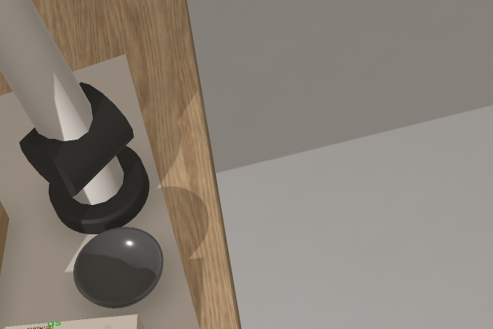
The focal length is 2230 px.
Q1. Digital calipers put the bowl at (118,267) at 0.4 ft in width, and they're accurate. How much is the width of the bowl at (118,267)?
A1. 0.4 ft

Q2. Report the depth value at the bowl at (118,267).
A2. It's 9.9 ft away.

